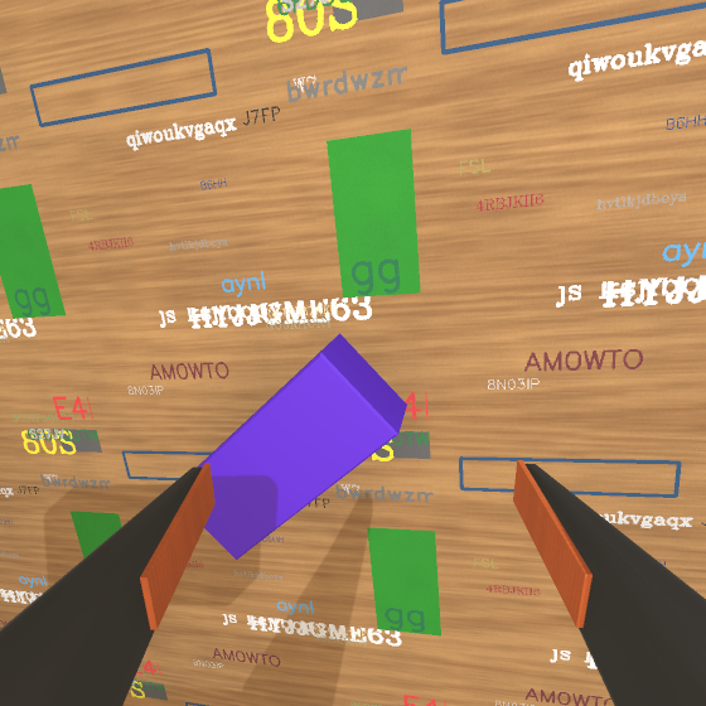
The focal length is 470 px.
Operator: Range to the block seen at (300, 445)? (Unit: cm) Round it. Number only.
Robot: 17
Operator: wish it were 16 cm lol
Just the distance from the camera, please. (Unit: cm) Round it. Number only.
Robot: 17
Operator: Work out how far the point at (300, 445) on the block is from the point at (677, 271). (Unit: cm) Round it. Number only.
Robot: 14
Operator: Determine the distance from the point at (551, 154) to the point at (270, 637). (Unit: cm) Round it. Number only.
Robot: 25
